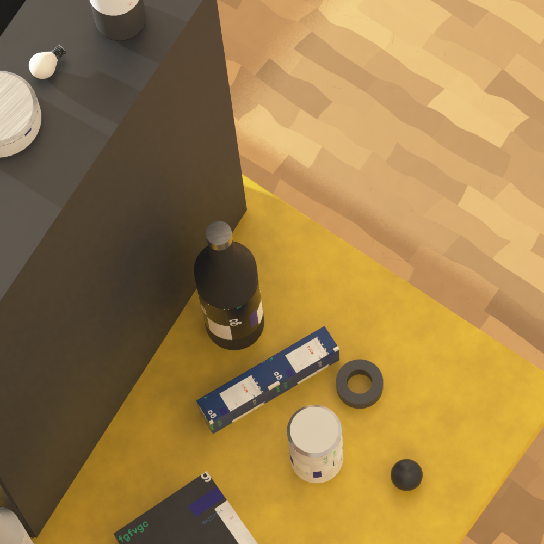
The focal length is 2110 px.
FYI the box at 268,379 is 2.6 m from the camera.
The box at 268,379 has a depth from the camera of 2.6 m.
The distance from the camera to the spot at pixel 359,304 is 2.7 m.
